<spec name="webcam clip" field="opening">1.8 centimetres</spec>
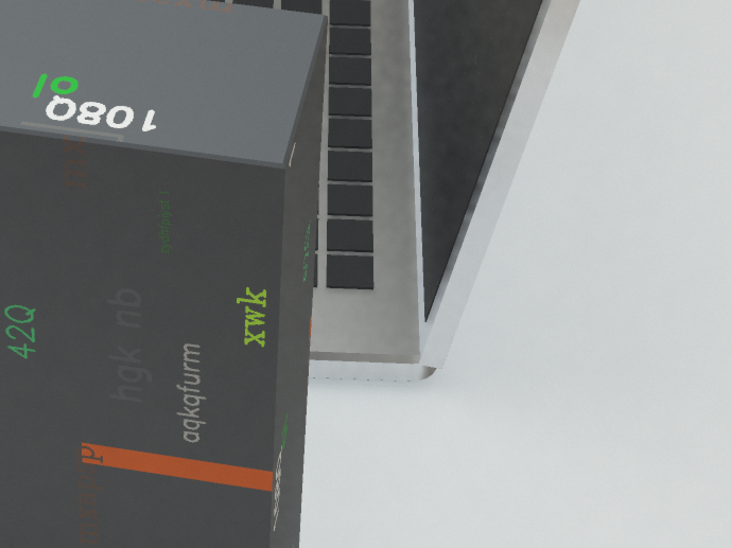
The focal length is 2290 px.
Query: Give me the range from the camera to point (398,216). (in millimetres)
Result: About 805 mm
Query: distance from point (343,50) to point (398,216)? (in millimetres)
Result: About 98 mm
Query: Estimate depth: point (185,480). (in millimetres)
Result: About 585 mm
